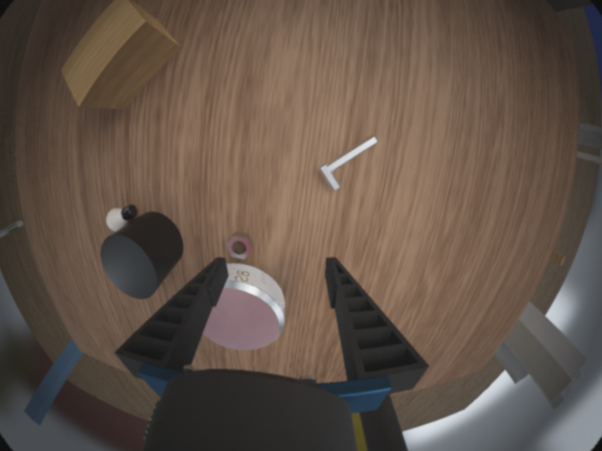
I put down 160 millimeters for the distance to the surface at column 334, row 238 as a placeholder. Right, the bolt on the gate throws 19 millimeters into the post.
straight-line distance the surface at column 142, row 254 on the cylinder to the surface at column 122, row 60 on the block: 135 millimeters
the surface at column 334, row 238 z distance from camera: 191 millimeters
